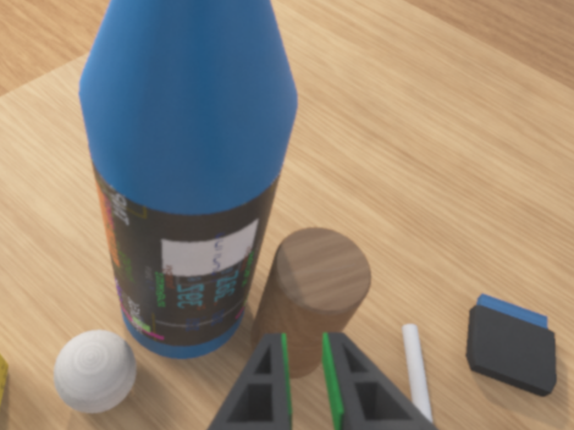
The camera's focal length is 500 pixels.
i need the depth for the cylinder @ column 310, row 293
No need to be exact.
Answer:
17 centimeters
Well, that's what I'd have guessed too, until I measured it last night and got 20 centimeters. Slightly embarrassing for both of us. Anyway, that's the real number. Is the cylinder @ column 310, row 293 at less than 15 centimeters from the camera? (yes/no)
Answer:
No
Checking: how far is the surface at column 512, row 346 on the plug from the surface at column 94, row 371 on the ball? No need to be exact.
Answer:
22 centimeters
